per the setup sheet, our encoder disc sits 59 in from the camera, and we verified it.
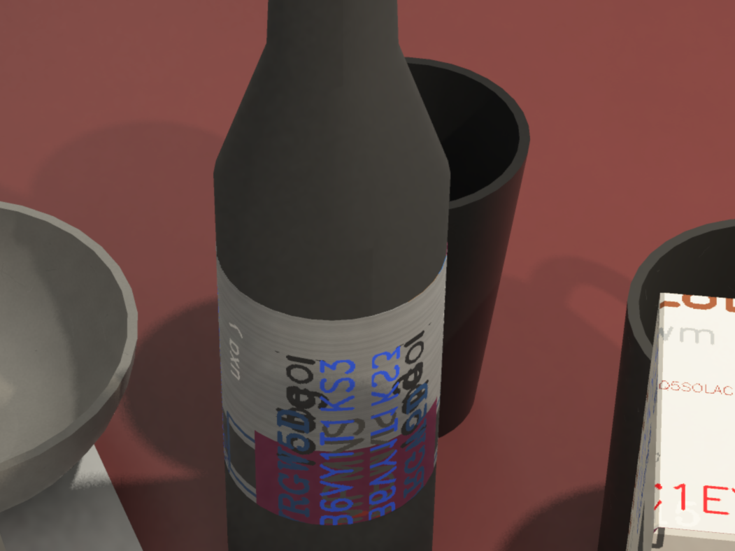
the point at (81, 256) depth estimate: 27.5 in.
